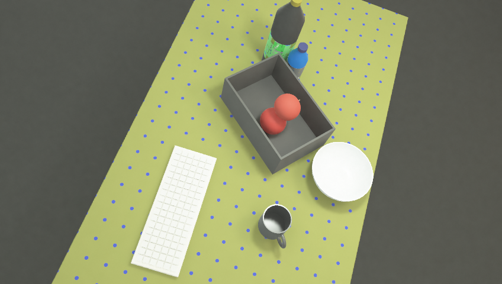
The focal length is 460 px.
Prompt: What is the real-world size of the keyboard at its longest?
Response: 0.35 m

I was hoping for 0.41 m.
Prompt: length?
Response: 0.35 m

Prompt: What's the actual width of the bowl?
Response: 0.18 m

